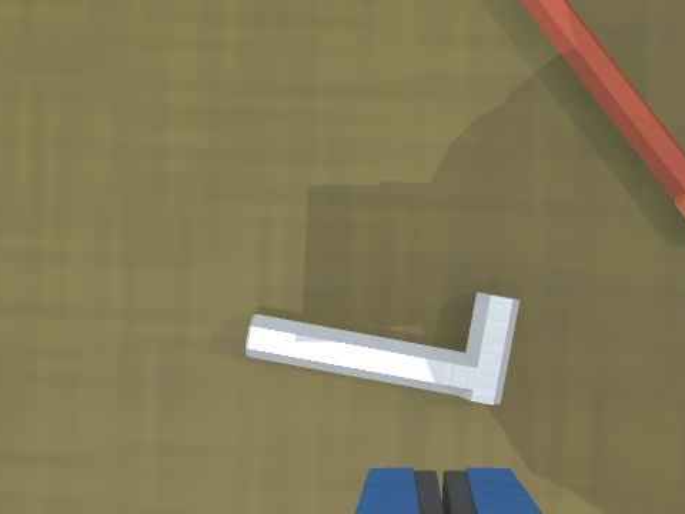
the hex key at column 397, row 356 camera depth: 16cm
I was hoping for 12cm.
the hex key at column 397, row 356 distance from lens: 16cm
